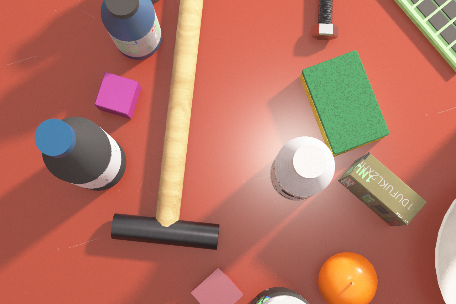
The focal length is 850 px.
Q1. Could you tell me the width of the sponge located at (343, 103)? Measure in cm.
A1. 6.5

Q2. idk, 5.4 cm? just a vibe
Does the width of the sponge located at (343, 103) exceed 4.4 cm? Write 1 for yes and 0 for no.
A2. 1

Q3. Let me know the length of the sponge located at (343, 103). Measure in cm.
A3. 9.6

